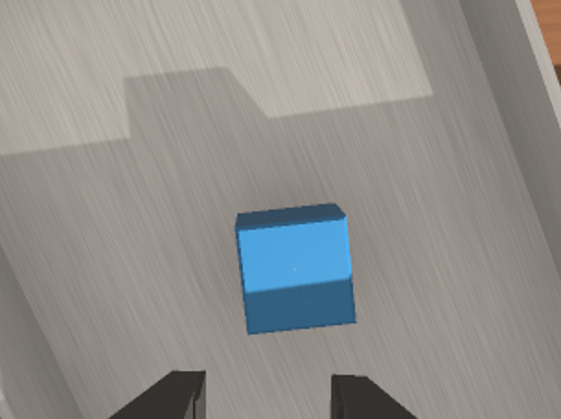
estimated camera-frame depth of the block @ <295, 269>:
22.9 cm
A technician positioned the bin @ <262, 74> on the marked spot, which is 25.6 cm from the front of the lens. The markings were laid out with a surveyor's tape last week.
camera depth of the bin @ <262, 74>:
25.6 cm
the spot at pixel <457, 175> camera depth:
26.3 cm
